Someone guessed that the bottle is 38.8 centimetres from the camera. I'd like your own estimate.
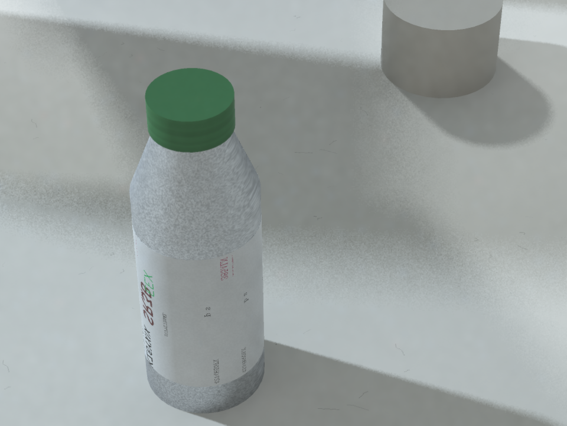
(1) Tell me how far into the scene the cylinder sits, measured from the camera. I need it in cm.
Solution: roughly 71.2 centimetres
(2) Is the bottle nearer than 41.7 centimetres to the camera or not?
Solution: no
